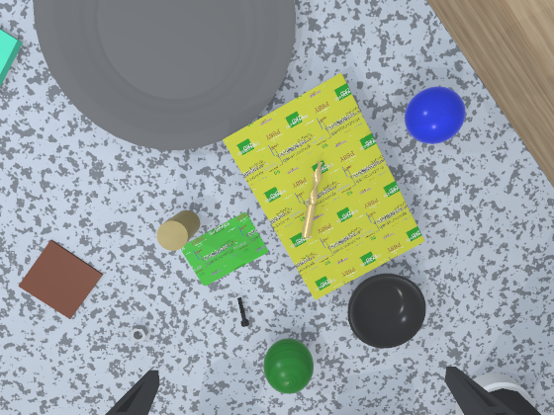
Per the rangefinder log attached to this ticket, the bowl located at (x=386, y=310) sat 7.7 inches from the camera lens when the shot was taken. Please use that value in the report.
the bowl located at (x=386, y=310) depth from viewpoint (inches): 7.7
